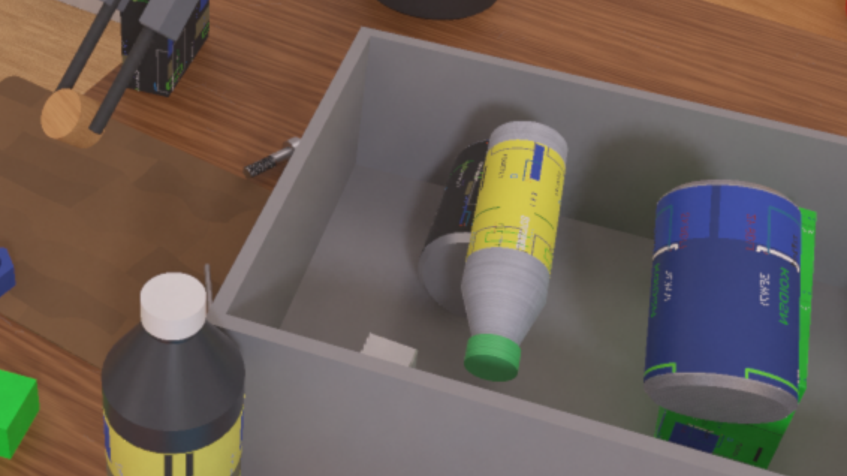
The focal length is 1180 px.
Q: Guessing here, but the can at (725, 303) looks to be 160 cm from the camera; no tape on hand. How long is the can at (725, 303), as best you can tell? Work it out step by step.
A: Distance: about 60.8 cm
Opposite edges: (720, 421), (724, 180)
Size in pixels = sqrt((724 - 720)^2 + (421 - 180)^2) = 241 px
True size = distance * size in pixels / focal length = 60.8 * 241 / 1180 = 12.4 cm
